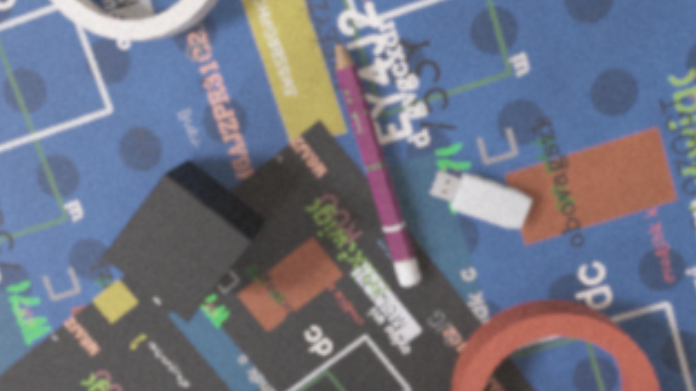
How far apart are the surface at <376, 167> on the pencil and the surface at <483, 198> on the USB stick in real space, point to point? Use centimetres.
5.5 centimetres

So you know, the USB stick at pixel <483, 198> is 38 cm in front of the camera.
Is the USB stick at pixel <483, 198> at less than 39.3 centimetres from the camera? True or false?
true

